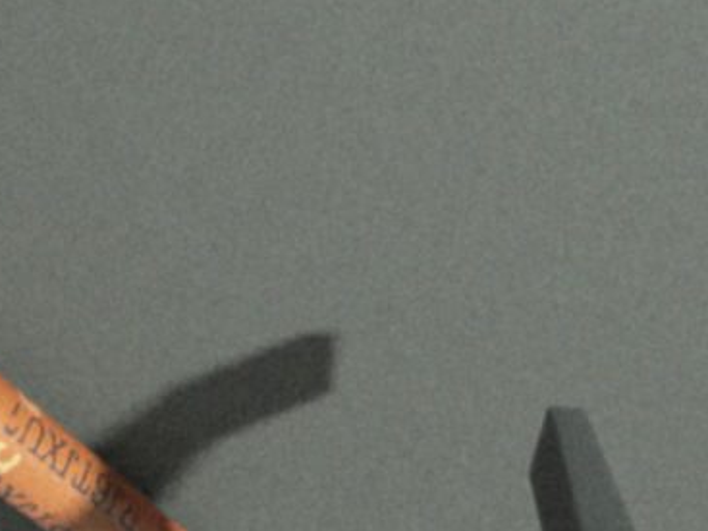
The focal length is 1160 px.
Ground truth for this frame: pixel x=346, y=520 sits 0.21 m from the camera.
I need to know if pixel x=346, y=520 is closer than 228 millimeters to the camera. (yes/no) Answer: yes
